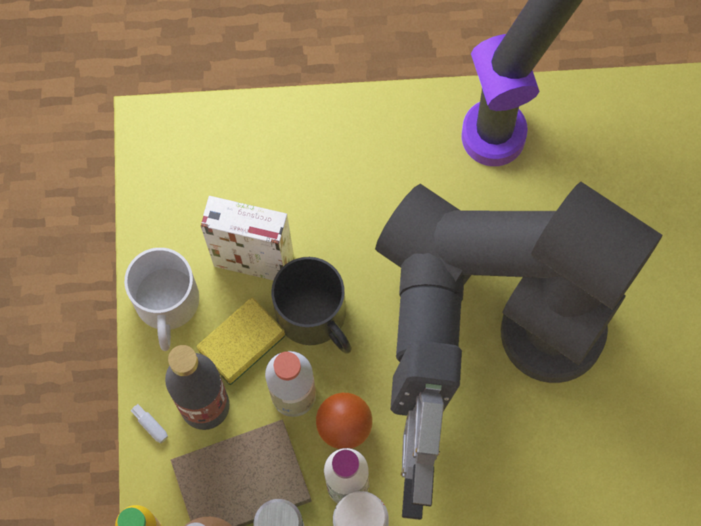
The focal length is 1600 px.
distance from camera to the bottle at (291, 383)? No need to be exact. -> 1.8 m
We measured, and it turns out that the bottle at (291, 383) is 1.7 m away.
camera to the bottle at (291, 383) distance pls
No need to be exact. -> 1.7 m
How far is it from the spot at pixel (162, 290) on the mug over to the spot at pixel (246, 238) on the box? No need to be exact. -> 0.2 m
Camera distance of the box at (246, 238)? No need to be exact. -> 1.7 m
